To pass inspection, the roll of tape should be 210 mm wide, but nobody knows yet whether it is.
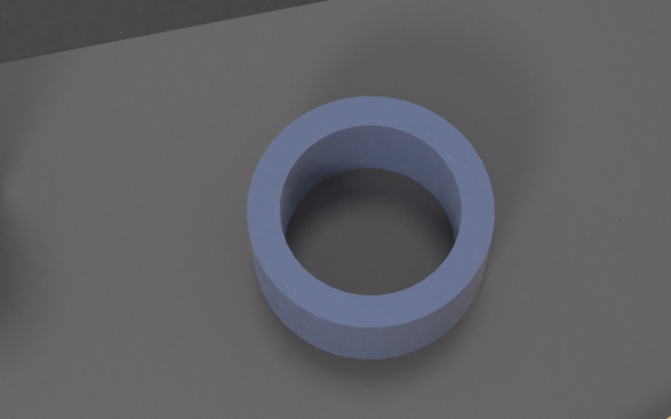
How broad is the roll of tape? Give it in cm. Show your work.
Depth ≈ 67.6 cm
Edge pixels: (248, 227), (493, 227)
Size in the image = 493 - 248 = 245 px
Focal length ≈ 1630 px
Physical size = depth · size in the image / focal length = 67.6 · 245 / 1630 = 10.2 cm
